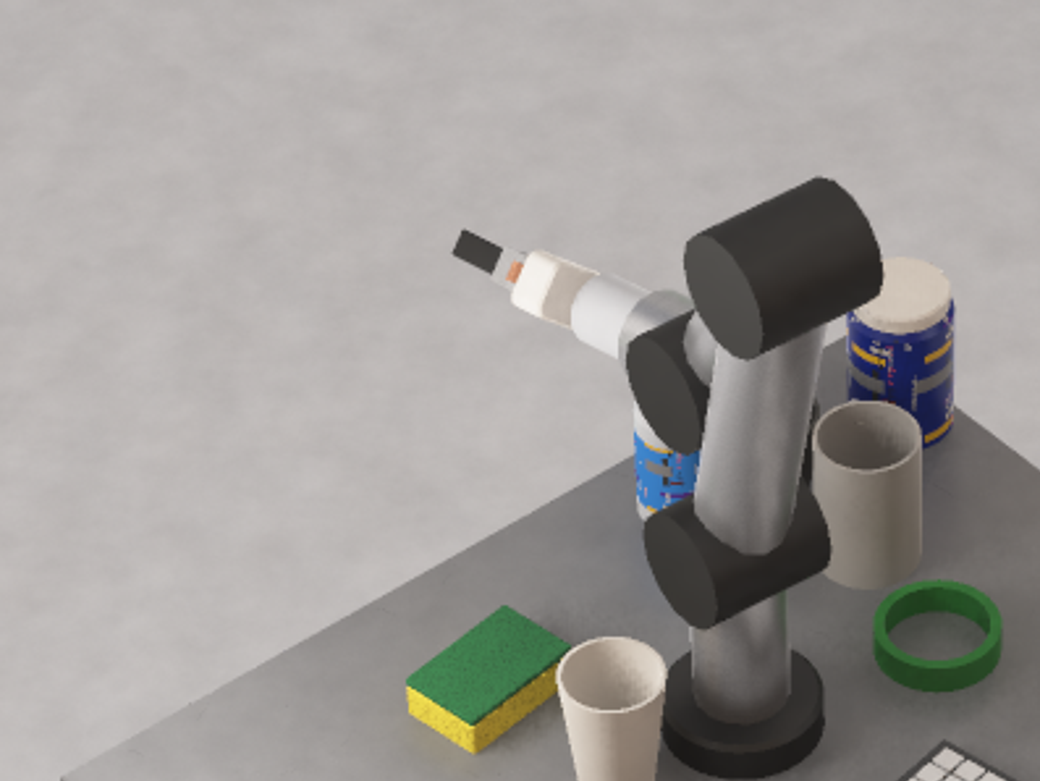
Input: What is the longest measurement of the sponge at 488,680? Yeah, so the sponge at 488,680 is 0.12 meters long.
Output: 0.12 meters.
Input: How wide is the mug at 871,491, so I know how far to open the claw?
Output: 0.08 meters
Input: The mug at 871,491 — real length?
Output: It's 0.15 meters long.
